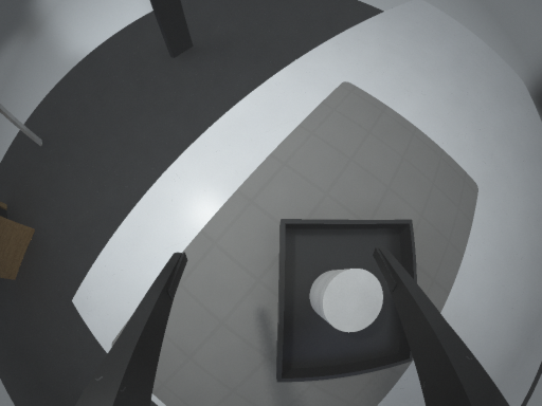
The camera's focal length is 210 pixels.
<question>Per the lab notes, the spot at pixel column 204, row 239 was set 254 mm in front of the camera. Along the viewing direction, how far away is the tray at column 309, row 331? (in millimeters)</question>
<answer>214 mm.</answer>
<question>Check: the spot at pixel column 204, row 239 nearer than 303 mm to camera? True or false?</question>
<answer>True.</answer>
